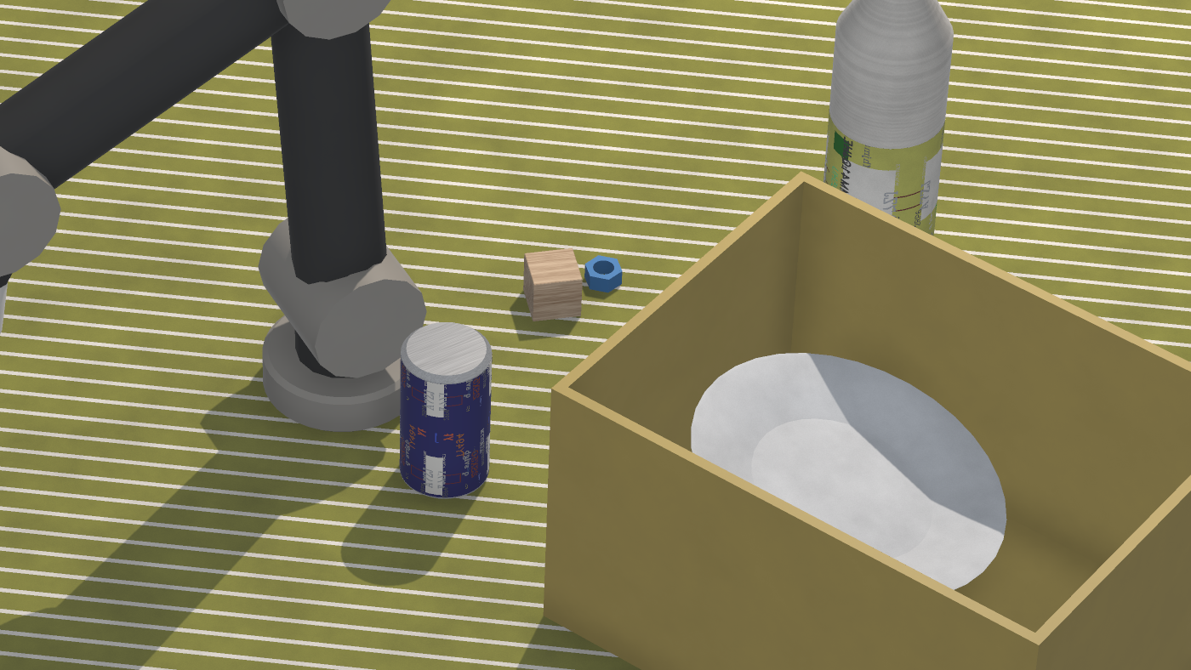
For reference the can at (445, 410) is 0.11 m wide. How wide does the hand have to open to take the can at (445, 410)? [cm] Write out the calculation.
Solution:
True span = 11.0 cm, as given
No estimate is needed, so the answer is 11.0 cm.
